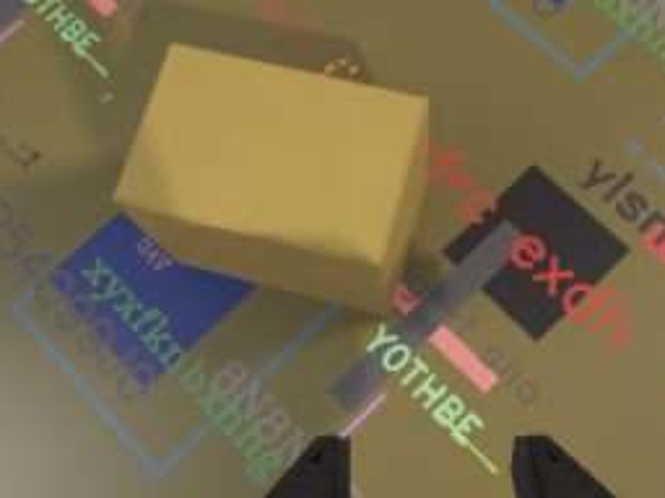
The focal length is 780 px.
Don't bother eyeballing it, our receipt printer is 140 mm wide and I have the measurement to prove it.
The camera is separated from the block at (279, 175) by 195 mm.
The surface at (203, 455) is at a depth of 232 mm.
